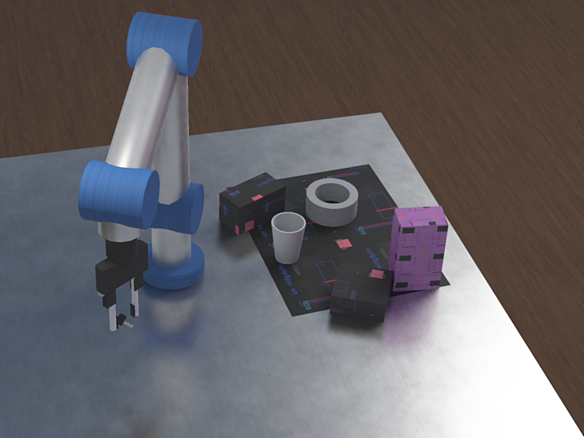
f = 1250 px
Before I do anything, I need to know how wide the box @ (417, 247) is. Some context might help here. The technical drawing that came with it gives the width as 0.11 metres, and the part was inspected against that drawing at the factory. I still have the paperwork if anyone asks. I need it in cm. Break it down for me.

Physical size = 11.0 cm (your figure)
There's nothing to calculate: the width is 11.0 cm.
